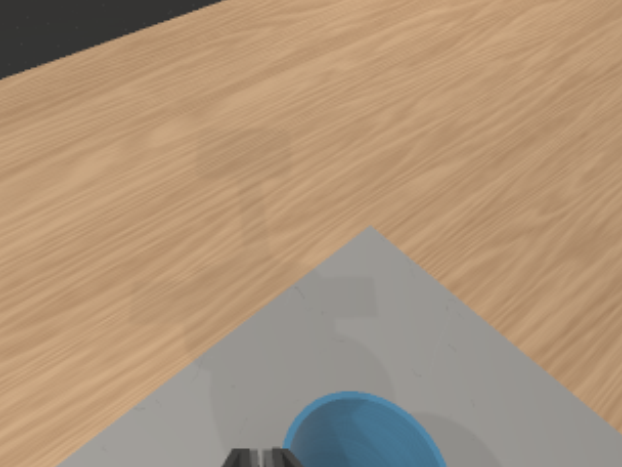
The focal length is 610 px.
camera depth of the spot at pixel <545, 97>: 58.5 centimetres
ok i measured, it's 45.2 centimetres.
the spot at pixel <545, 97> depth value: 45.2 centimetres
